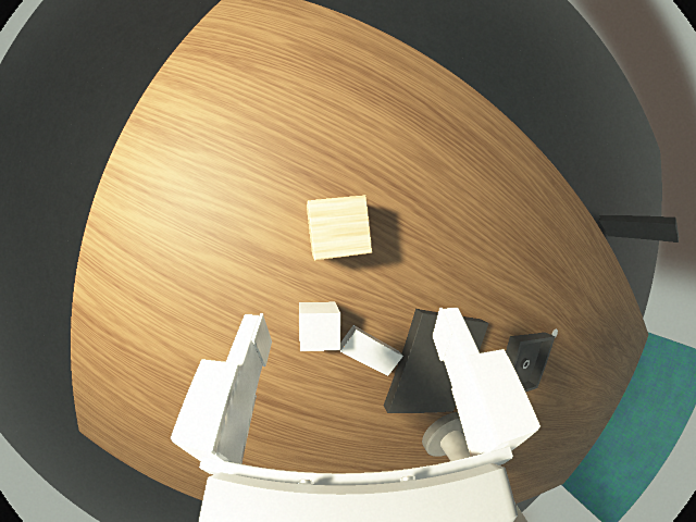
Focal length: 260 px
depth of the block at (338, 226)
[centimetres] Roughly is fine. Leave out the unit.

23

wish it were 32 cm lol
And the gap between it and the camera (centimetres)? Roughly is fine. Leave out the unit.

23

